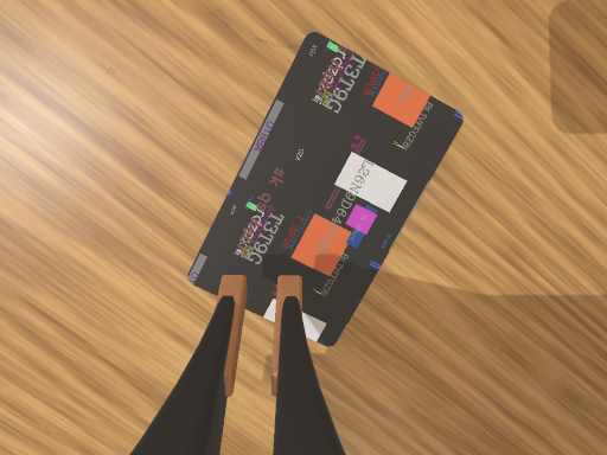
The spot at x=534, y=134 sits 16.4 cm from the camera.
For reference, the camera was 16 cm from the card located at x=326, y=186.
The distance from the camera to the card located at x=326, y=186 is 16 cm.
